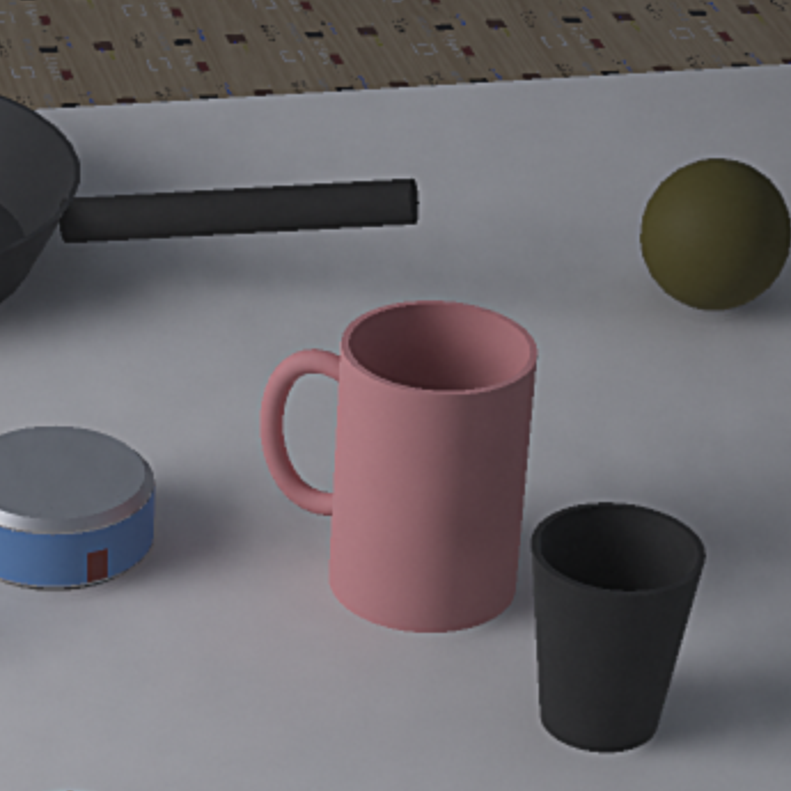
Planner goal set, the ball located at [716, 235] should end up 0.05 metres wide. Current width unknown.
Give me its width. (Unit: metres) 0.07 metres
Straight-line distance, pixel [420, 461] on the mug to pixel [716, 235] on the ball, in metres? 0.31 metres
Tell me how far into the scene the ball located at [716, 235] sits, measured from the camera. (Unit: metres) 1.51 metres
